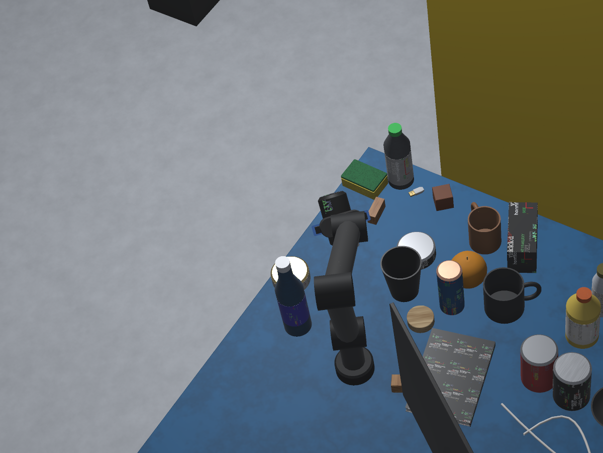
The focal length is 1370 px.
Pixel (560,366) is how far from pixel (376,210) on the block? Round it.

~61 centimetres

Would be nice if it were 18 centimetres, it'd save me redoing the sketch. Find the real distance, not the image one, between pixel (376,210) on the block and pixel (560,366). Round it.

~61 centimetres

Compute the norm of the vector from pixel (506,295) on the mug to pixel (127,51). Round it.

~200 centimetres

